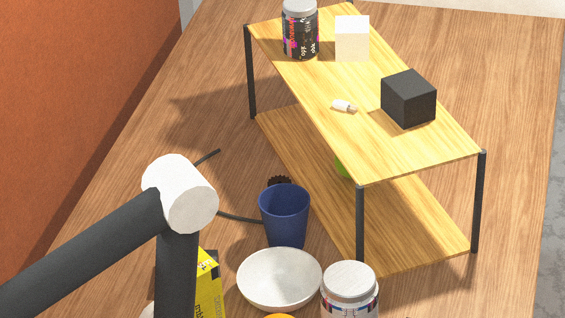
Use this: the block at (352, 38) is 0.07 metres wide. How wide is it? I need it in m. 0.07 metres.
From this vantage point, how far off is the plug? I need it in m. 2.15 metres.
